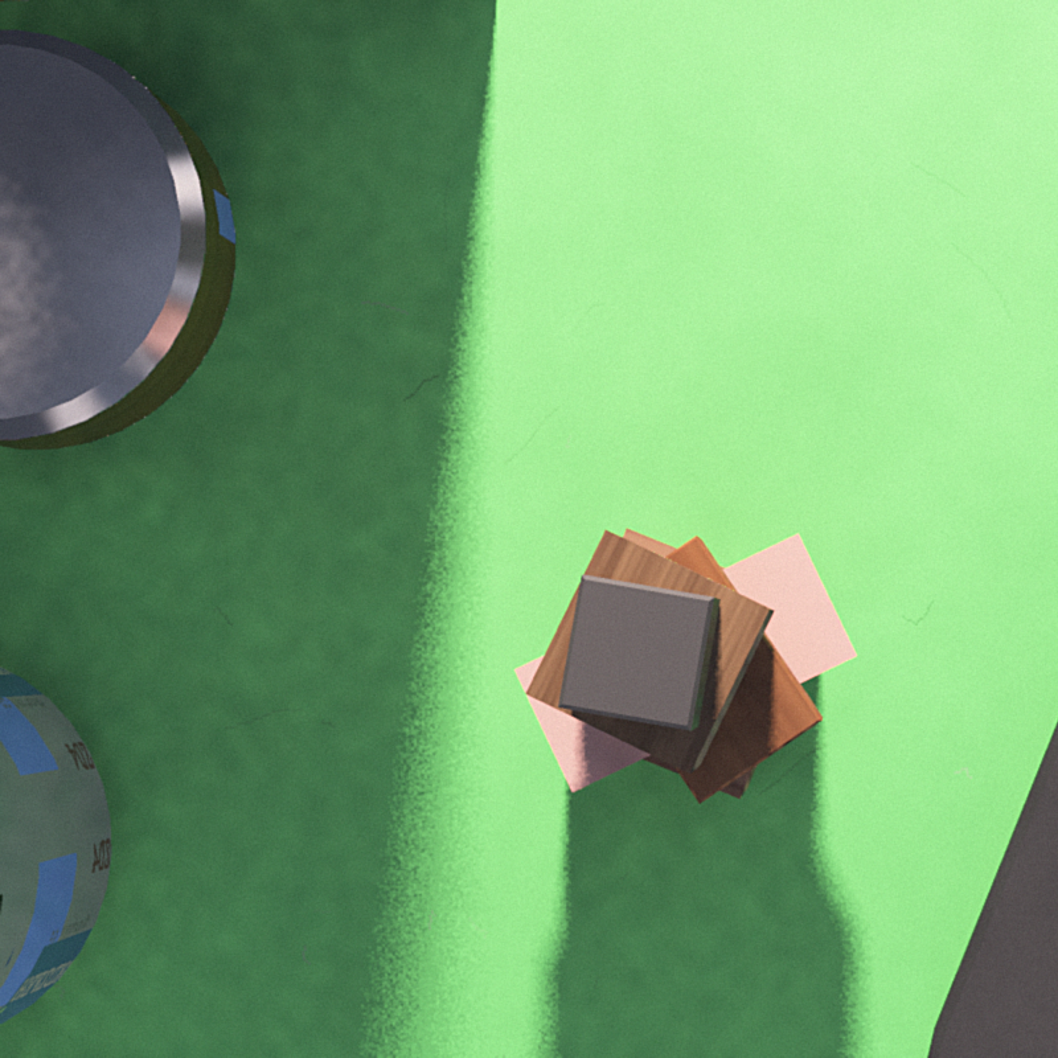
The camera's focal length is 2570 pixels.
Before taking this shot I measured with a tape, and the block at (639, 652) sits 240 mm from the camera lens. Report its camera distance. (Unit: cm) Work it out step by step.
Distance from the camera = 24.0 cm (given)
So the depth is 24.0 cm.
